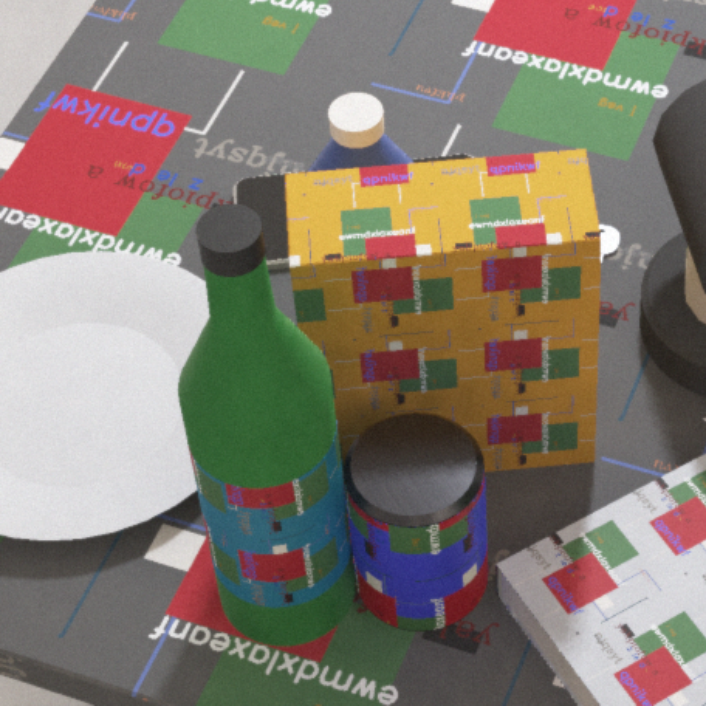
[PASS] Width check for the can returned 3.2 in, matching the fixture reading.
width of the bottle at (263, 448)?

Around 3.3 in

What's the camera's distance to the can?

Around 50.5 in

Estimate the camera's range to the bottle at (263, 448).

Around 47.8 in

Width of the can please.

3.2 in

